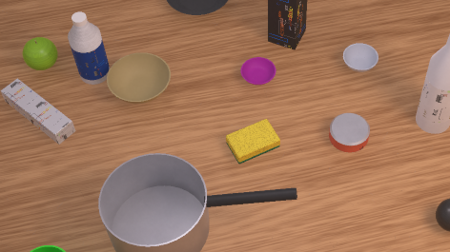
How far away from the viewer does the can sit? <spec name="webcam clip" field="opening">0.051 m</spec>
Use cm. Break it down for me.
True size ≈ 8.4 cm
Opposite edges: (329, 133), (369, 133)
Size in pixels = 369 − 329 = 40 px
Focal length ≈ 780 px
Distance = focal length × true size / size in pixels = 780 × 8.4 / 40 = 163.8 cm
